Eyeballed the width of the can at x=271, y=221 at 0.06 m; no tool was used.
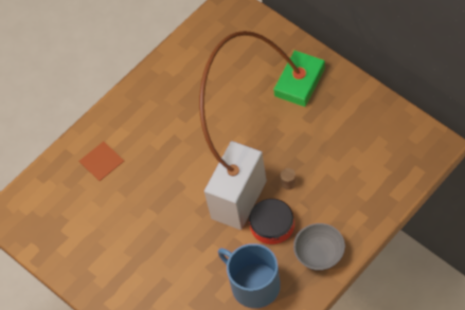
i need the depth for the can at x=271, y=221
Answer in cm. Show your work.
Real size: about 8.4 cm
Endpoints: (249, 221), (293, 221)
Apparent size = 293 - 249 = 44 px
Focal length: about 1150 px
Depth = focal length * real size / apparent size = 1150 * 8.4 / 44 = 219.5 cm
